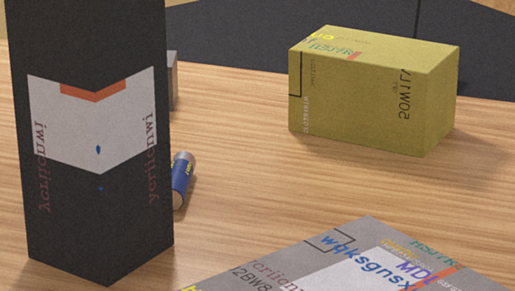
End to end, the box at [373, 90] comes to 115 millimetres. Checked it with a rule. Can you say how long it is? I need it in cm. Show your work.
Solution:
Physical size = 11.5 cm (your figure)
Answer: 11.5 cm
